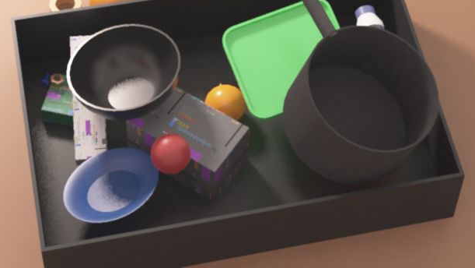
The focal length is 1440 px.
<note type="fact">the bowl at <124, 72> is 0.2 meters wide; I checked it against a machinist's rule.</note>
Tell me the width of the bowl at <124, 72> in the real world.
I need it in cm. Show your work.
Real span = 20.0 cm (given)
So the width is 20.0 cm.
